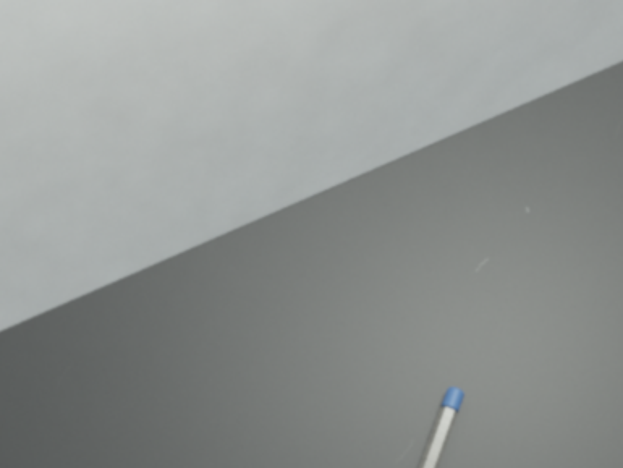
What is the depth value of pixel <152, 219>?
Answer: 100.5 centimetres
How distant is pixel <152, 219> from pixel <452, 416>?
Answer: 71.7 centimetres
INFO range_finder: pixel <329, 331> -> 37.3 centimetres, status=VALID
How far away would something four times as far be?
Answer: 149.2 centimetres
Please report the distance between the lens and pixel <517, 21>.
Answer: 104 centimetres
